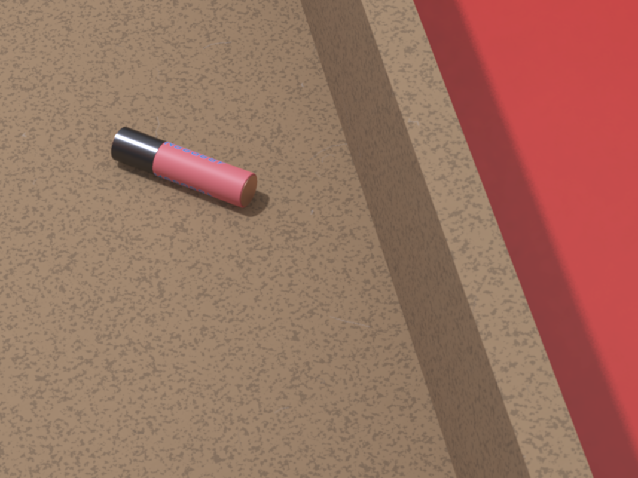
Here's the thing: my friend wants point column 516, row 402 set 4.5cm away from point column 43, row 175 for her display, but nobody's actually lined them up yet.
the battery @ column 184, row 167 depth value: 69.8cm
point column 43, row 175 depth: 70.9cm
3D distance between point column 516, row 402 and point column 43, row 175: 20.9cm
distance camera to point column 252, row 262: 68.4cm
